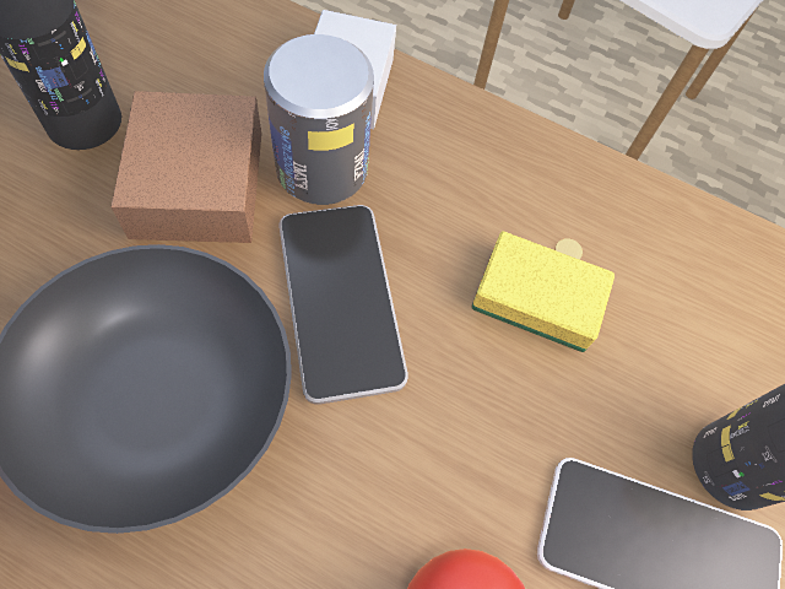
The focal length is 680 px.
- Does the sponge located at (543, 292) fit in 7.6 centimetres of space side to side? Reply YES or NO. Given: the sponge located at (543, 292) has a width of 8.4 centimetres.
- NO
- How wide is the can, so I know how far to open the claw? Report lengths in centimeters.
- about 9.4 centimetres
